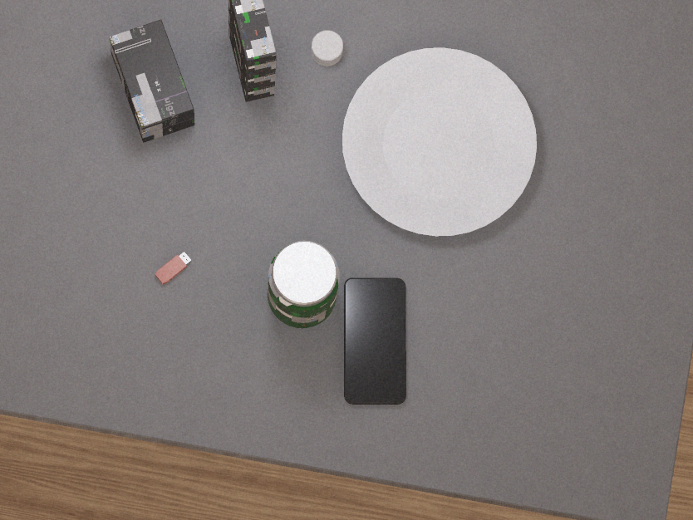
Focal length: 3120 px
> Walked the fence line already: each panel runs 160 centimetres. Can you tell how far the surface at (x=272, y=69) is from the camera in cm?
roughly 383 cm
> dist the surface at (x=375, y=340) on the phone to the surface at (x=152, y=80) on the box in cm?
roughly 42 cm
